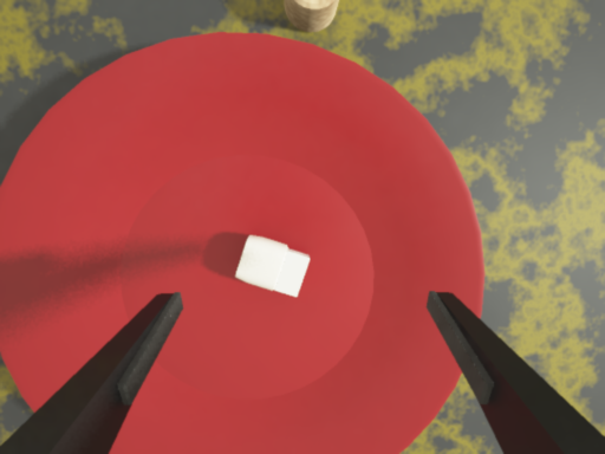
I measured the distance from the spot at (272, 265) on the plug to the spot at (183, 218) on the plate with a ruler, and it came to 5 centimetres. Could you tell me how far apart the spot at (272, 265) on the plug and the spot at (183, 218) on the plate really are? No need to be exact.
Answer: 5 centimetres
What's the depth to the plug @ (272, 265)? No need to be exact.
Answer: 15 centimetres
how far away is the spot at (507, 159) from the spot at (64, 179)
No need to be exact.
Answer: 21 centimetres
